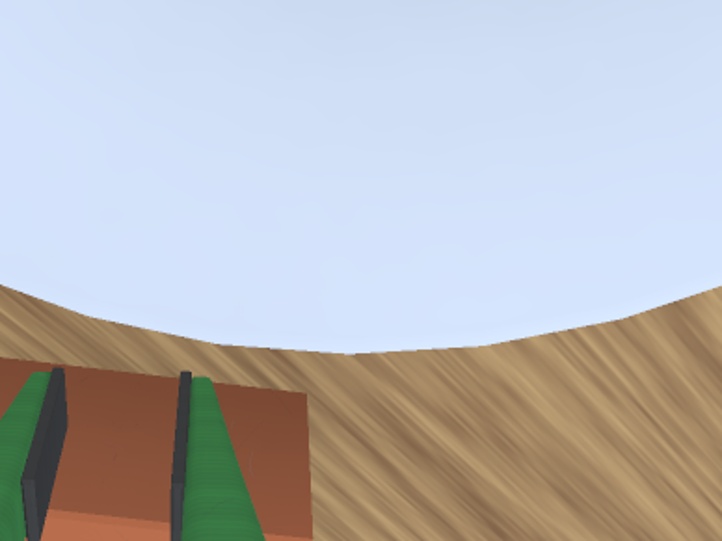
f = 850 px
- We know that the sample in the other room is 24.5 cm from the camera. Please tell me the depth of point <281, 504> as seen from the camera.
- 13.6 cm
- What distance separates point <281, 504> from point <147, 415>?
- 2.8 cm
